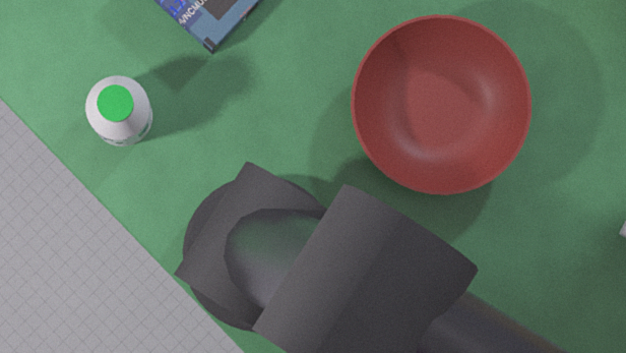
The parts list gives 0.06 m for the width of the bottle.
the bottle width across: 0.06 m
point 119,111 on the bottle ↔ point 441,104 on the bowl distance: 0.35 m
